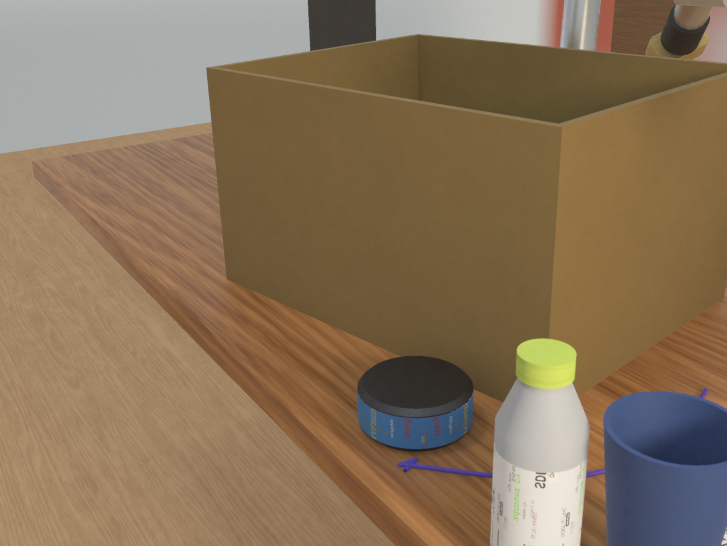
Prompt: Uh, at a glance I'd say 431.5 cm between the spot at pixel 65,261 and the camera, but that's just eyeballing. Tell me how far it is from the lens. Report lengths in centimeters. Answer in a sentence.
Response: It's 315.4 cm away.

